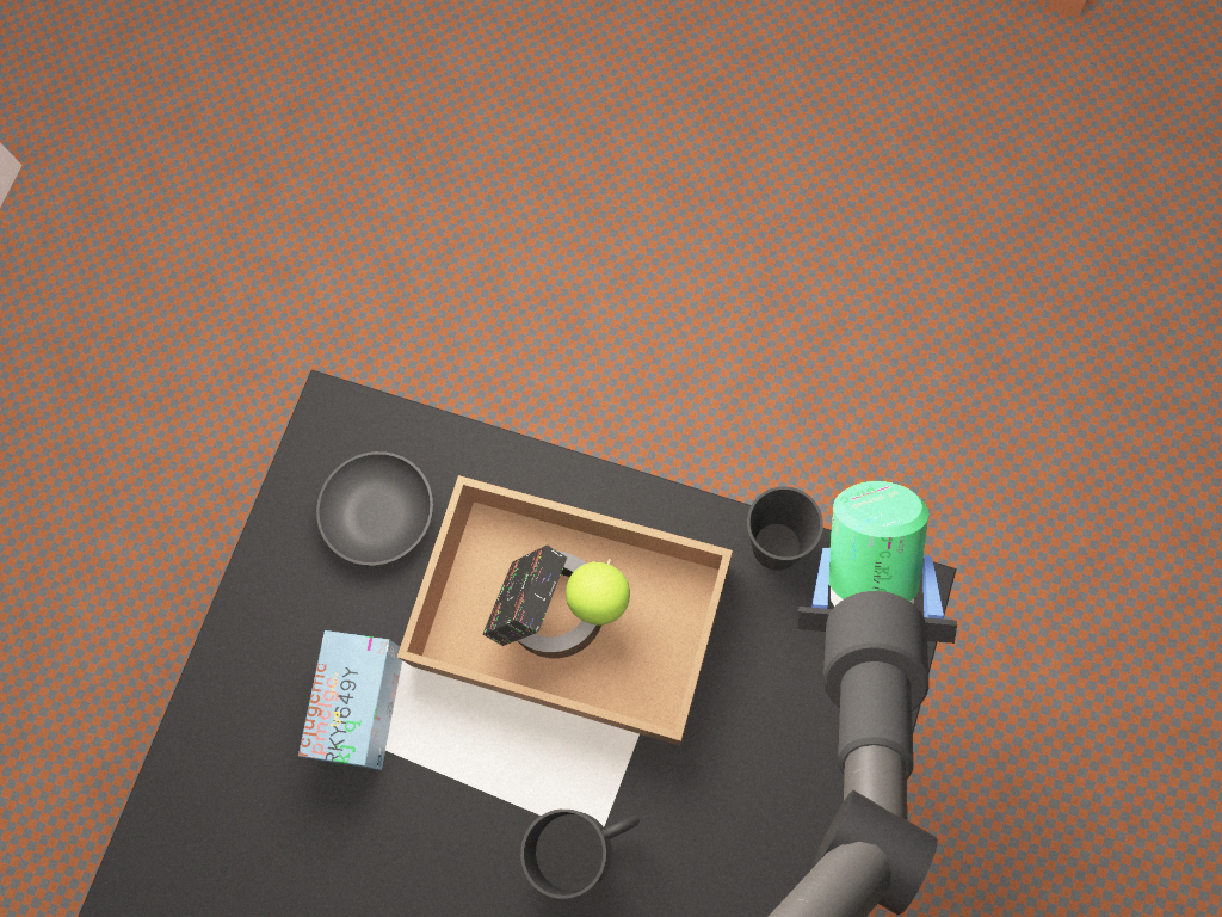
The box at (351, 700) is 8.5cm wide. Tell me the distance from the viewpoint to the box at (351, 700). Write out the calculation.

True size ≈ 8.5 cm (your figure)
Edge pixels: (311, 691), (392, 707)
Apparent size = √((392 - 311)² + (707 - 691)²) = 83 px
Focal length ≈ 1250 px
Depth = focal length × true size / apparent size = 1250 × 8.5 / 83 = 128.0 cm
